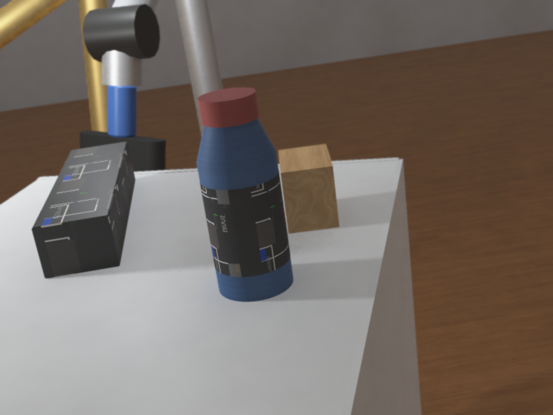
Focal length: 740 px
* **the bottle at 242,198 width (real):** 41 millimeters
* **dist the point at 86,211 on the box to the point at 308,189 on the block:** 139 millimeters
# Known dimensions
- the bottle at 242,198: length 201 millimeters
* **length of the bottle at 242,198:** 201 millimeters
